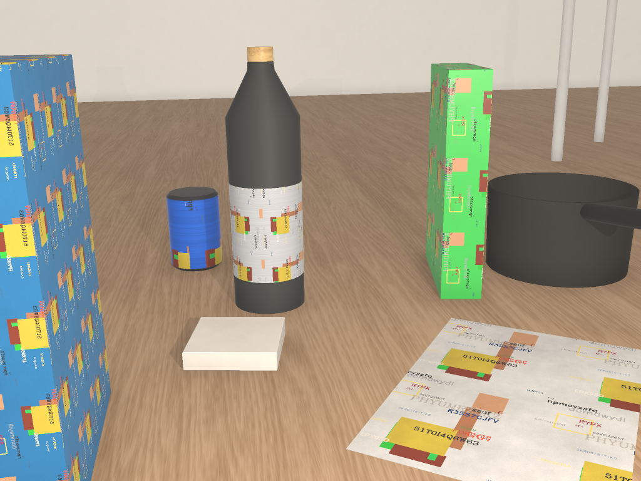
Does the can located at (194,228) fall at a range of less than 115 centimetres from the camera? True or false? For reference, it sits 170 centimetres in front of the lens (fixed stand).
false
